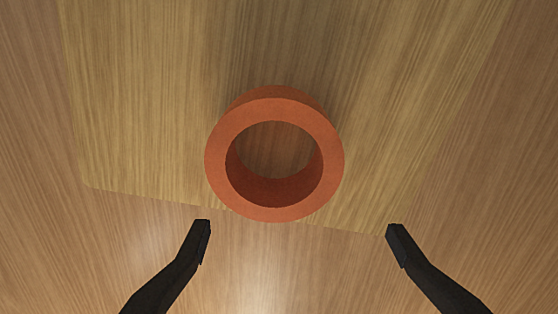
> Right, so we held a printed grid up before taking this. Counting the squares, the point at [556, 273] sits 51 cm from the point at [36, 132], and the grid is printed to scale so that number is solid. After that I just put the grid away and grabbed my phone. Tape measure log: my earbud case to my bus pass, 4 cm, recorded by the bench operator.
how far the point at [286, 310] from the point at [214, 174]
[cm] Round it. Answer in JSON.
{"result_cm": 21}
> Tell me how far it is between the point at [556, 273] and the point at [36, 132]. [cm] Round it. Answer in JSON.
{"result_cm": 51}
